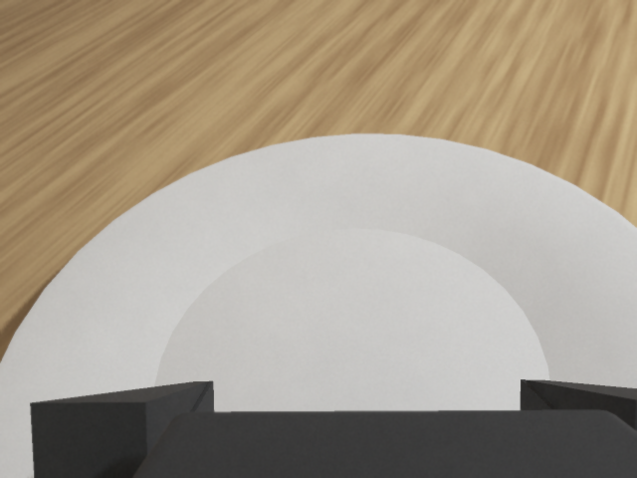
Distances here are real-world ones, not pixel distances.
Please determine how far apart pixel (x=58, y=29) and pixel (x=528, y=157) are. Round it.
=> Straight line: 15 inches.
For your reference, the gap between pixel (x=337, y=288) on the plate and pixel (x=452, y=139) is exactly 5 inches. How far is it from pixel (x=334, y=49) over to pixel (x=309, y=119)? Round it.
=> It comes to 4 inches.
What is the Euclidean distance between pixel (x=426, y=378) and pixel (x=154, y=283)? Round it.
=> It comes to 5 inches.
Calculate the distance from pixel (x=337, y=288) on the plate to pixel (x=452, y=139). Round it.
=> I get 5 inches.
